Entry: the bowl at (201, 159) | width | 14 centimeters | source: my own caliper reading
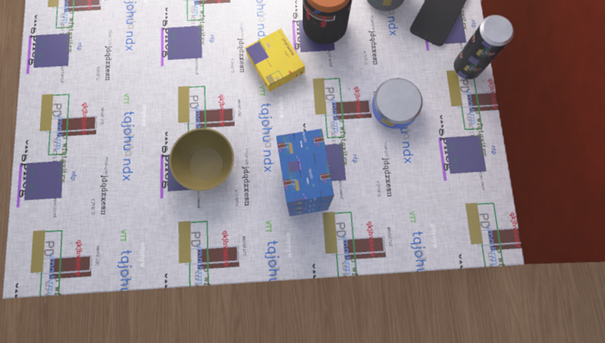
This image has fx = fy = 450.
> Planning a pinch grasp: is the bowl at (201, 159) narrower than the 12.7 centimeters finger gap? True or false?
false
